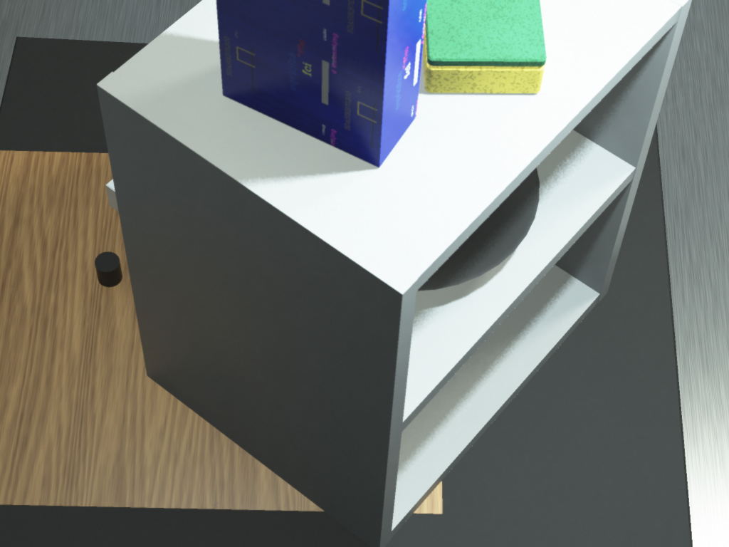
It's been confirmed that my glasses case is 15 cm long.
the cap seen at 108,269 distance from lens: 112.4 cm
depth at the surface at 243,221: 83 cm
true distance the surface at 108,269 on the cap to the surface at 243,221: 31.9 cm
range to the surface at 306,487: 103.4 cm
